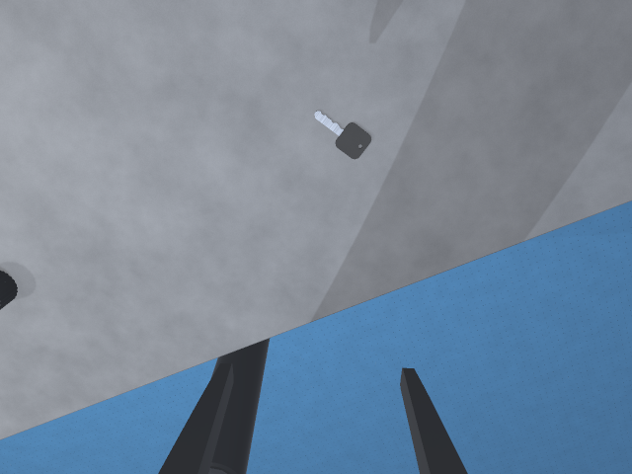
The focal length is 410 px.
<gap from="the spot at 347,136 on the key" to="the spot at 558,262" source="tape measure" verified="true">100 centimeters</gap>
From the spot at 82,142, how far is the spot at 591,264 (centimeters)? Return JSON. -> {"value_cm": 118.2}
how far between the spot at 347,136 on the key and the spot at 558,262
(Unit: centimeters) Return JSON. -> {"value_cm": 100}
